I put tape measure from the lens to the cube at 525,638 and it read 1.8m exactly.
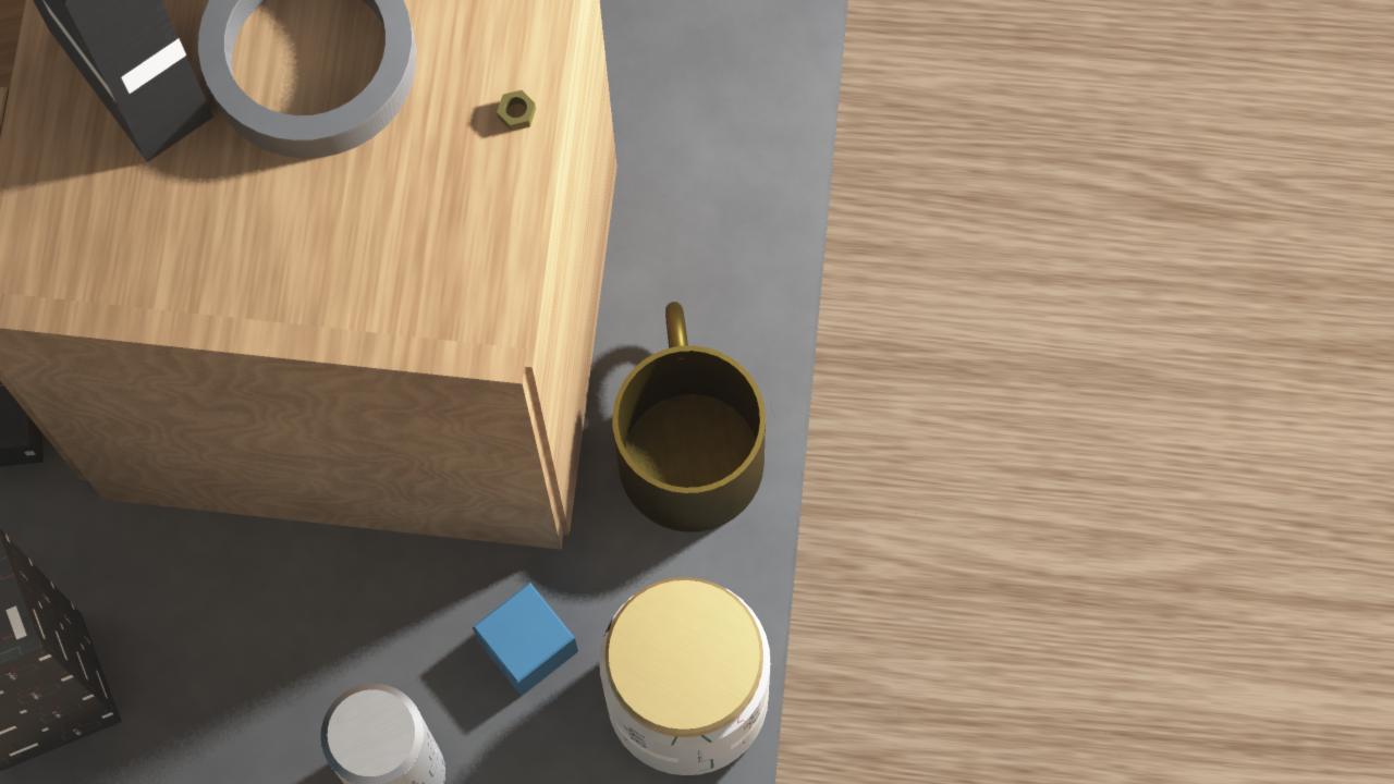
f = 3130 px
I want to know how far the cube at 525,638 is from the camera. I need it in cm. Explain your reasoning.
Depth = 180.0 cm (from the question)
So the depth is 180.0 cm.
